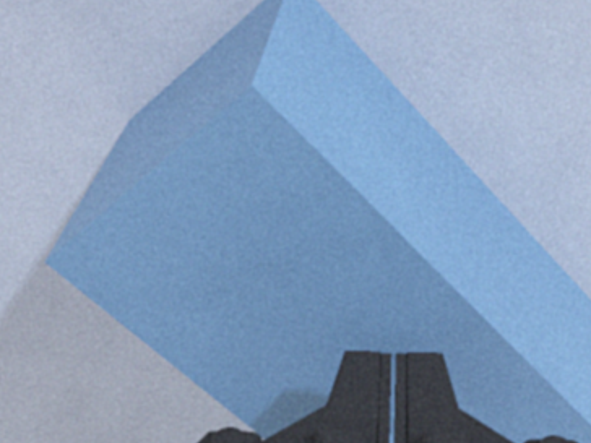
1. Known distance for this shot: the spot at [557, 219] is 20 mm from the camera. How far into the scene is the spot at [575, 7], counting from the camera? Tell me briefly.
17.8 centimetres from the camera.
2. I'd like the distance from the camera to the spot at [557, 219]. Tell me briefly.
It looks closer to 20.3 centimetres, so I'd double-check that 20 mm.
